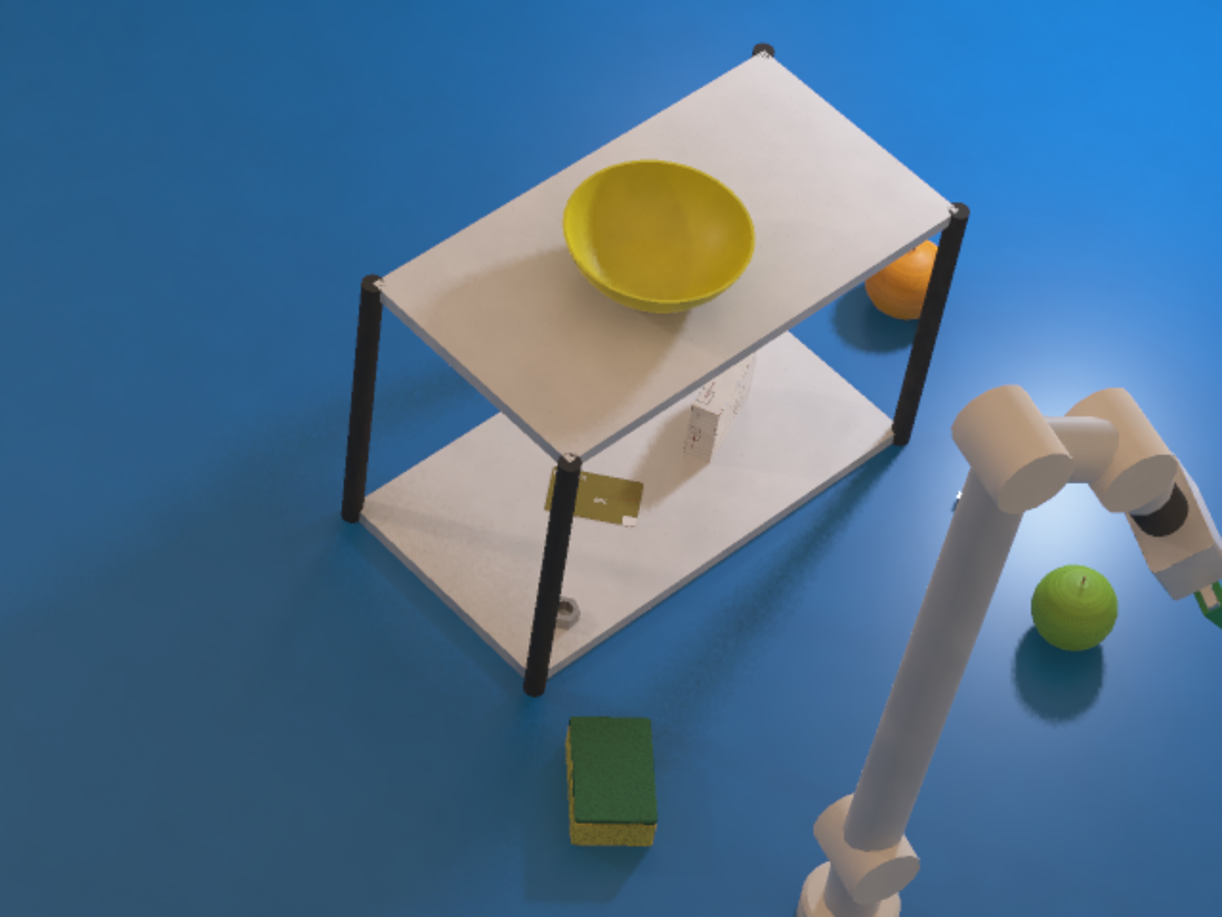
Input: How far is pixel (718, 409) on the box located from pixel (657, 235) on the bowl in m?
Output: 0.25 m.
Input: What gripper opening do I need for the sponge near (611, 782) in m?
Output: 0.07 m.
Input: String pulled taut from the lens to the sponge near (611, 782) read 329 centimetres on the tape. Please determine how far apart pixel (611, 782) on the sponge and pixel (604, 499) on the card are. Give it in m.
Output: 0.33 m.
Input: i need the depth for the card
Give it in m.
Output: 3.52 m.
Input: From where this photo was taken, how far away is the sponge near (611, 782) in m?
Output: 3.29 m.
